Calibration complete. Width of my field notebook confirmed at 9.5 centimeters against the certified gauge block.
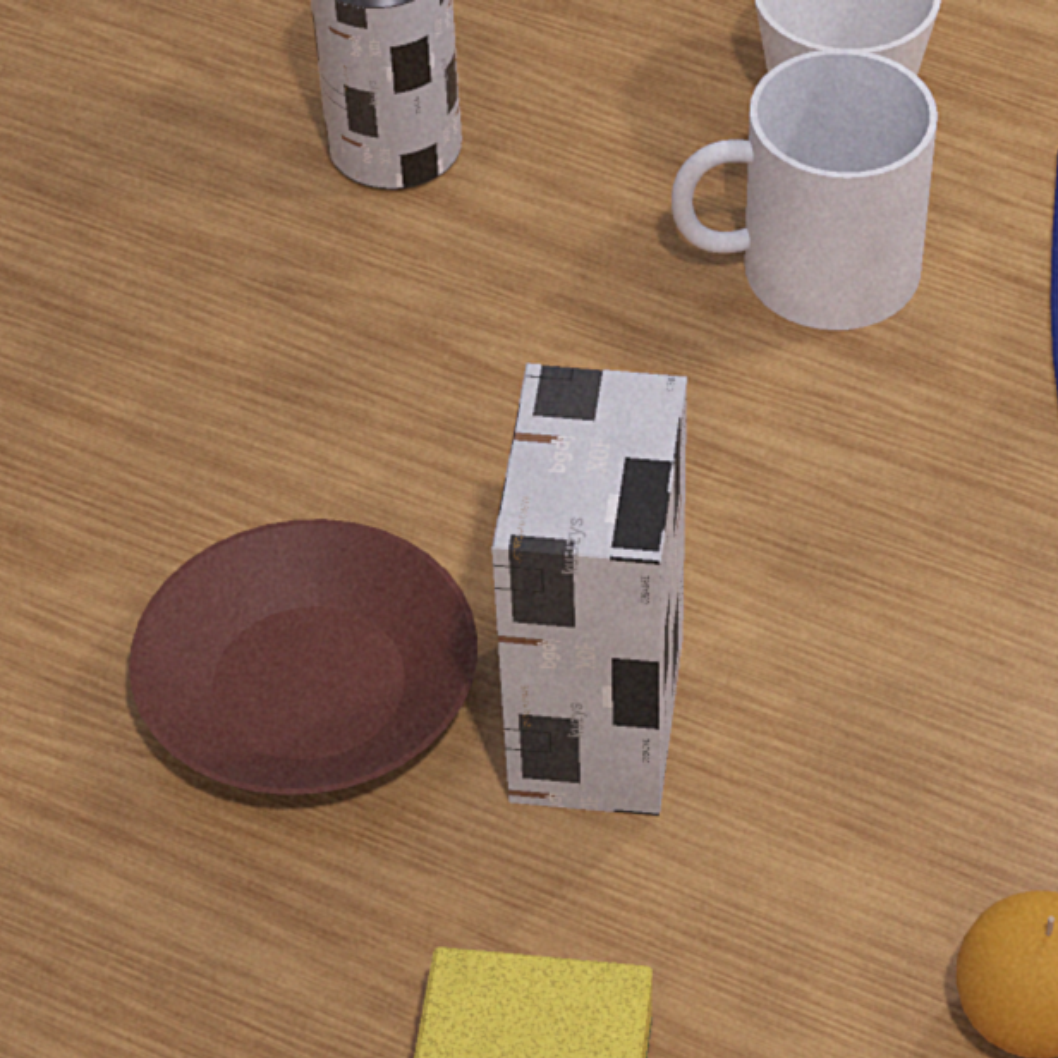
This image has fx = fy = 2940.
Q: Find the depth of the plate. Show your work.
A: Real span: about 14.5 cm
Opposite edges: (131, 656), (476, 656)
Apparent span = 476 - 131 = 345 px
Distance from the camera = focal length * real span / apparent span = 2940 * 14.5 / 345 = 123.6 cm
